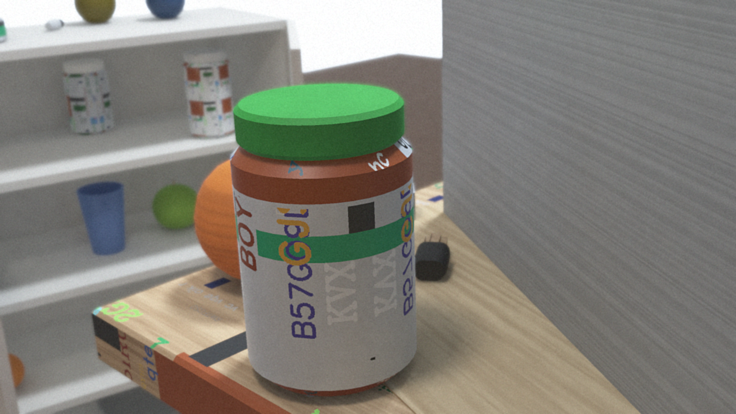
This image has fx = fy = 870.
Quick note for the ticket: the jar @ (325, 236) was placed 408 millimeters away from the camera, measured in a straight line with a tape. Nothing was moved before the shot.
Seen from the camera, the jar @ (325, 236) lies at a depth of 408 millimeters.
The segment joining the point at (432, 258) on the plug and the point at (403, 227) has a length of 144 millimeters.
